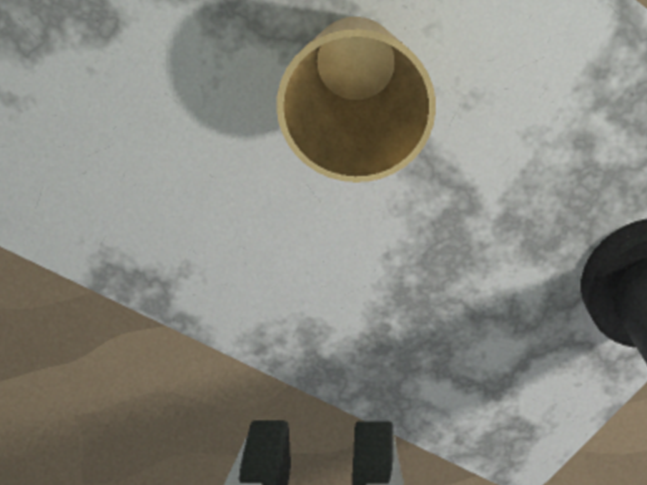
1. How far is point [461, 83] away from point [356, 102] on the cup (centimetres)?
6.1 cm
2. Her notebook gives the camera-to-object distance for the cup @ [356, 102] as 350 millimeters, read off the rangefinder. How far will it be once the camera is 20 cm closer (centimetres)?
15 cm
